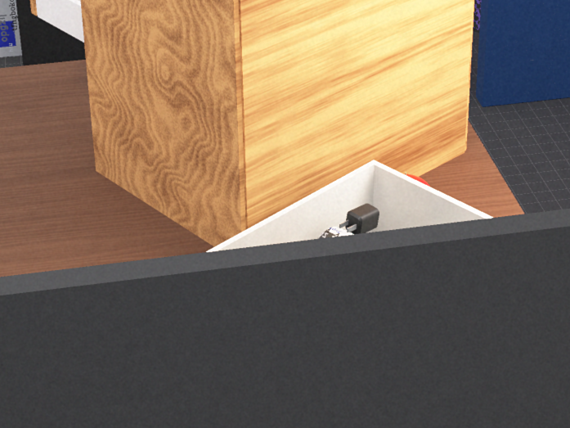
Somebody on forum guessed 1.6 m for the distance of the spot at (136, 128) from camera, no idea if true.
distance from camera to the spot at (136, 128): 2.07 m
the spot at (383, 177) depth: 1.96 m
